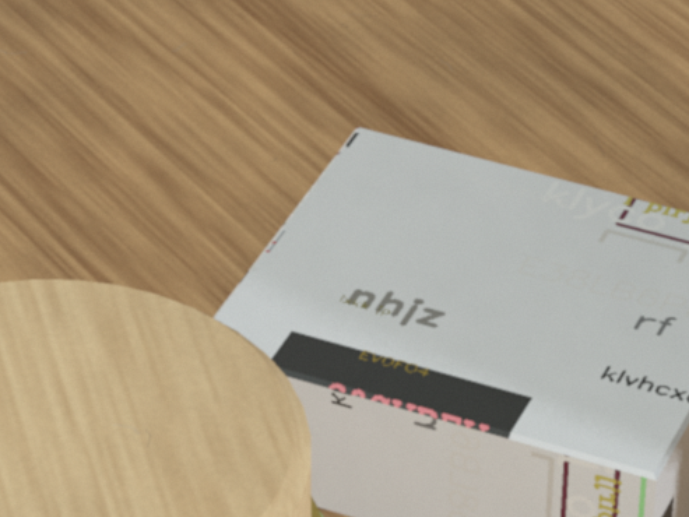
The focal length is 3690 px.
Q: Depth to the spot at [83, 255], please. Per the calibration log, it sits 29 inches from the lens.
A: 29 inches
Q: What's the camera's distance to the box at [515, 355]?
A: 26.1 inches
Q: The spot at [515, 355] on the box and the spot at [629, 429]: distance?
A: 1.1 inches
